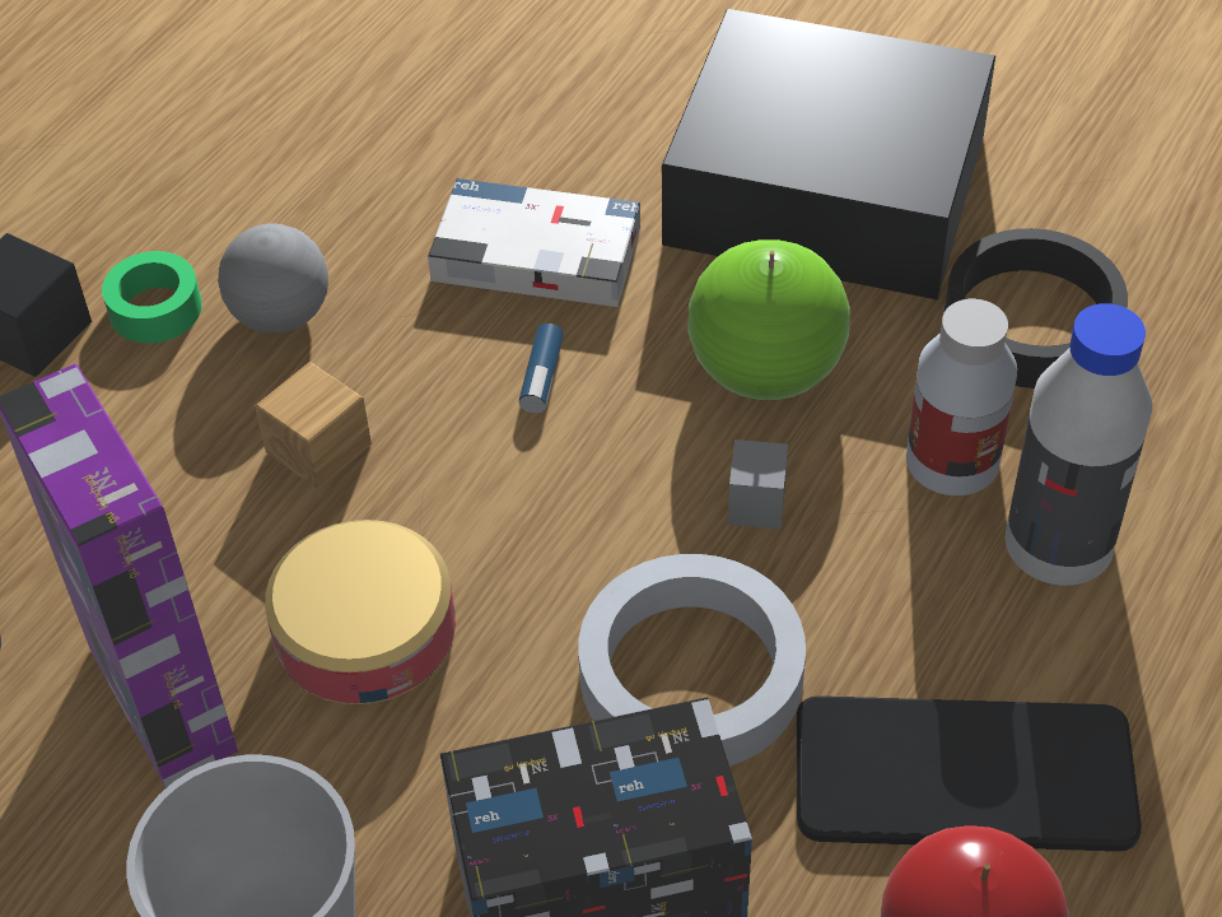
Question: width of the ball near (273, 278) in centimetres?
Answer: 5.5

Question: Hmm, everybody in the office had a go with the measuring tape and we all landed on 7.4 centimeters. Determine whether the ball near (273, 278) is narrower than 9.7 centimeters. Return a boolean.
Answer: true

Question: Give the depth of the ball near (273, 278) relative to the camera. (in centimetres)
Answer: 144.1

